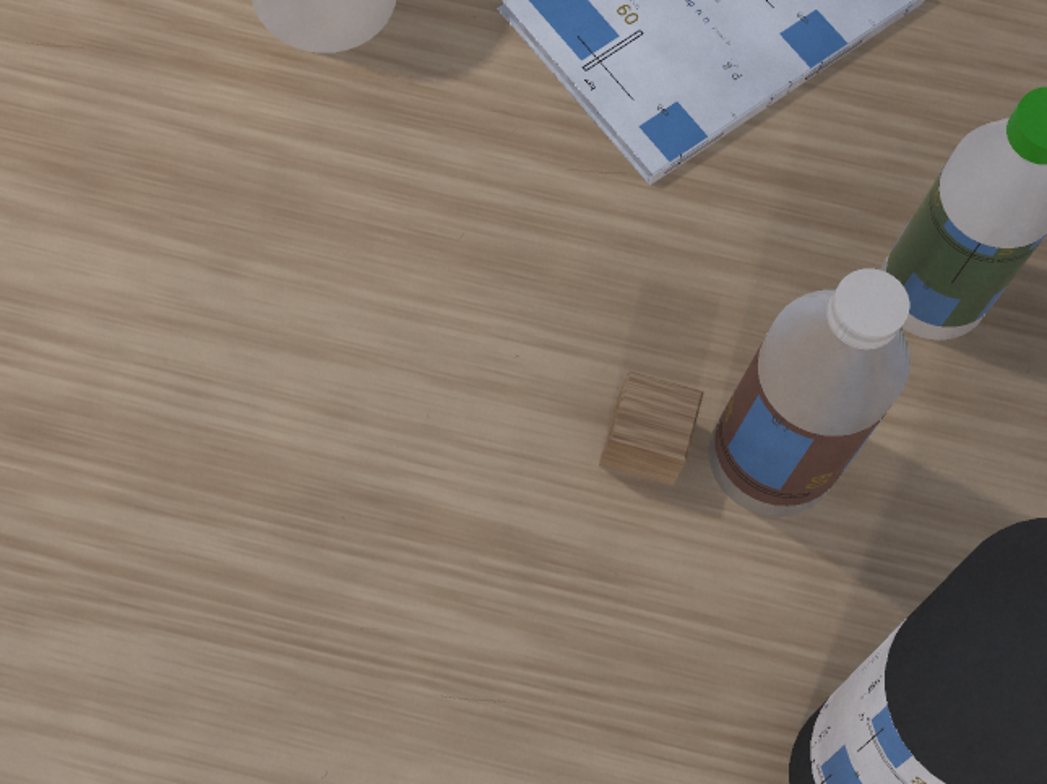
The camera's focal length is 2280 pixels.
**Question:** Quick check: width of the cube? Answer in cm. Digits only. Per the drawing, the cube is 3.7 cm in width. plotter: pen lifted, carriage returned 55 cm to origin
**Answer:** 3.7

